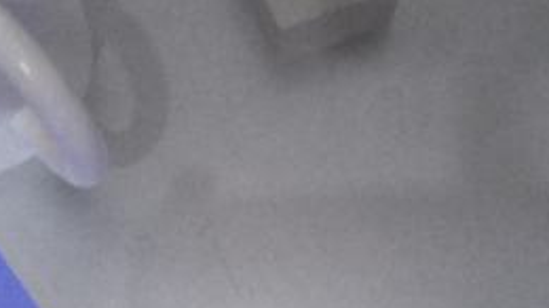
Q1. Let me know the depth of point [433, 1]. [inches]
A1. Roughly 11.8 inches

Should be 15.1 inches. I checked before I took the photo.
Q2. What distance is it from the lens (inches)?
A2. 15.1 inches

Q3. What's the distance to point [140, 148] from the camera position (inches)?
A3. Roughly 13.9 inches

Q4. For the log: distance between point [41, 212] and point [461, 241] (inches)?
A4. Roughly 6.1 inches

